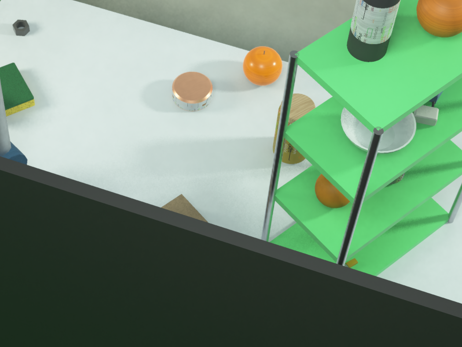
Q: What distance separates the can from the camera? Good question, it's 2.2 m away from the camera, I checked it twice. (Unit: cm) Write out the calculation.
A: Depth ≈ 220.0 cm (from the question)
There's nothing to calculate: the depth is 220.0 cm.
